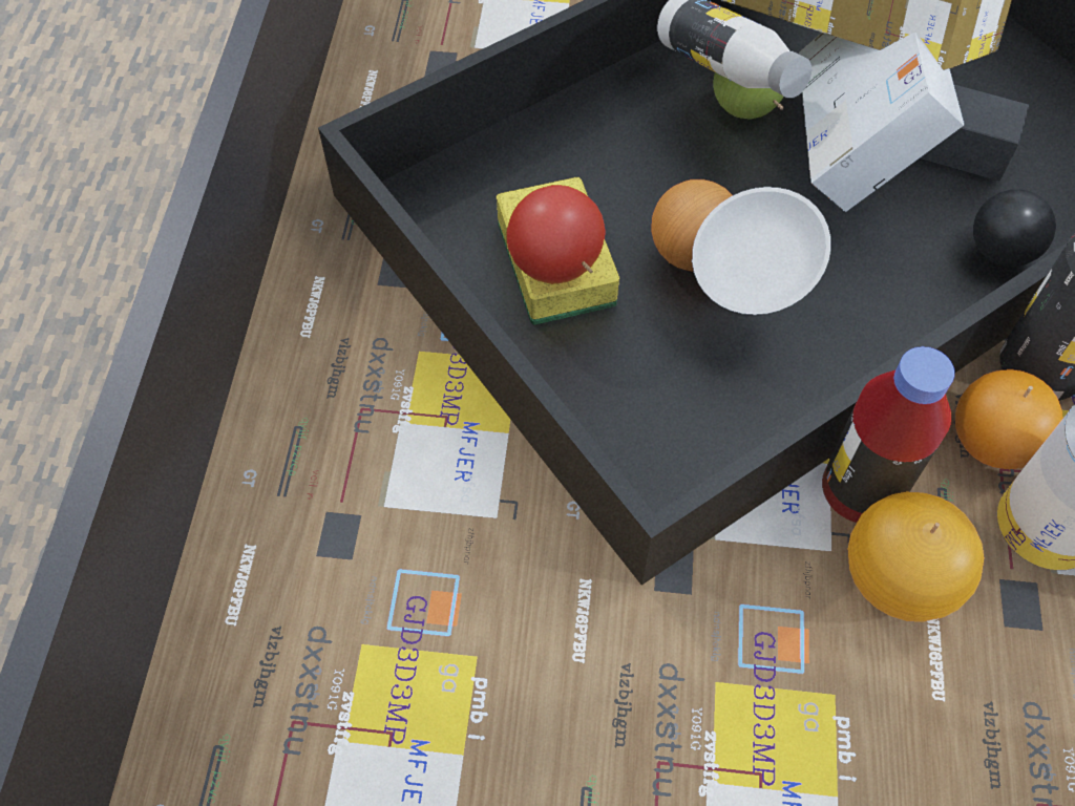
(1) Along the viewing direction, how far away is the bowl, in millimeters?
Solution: 794 mm
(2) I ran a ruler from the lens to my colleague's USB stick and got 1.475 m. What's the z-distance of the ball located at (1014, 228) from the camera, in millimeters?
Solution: 815 mm
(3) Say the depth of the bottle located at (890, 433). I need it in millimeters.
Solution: 661 mm
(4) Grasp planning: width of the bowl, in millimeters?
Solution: 93 mm
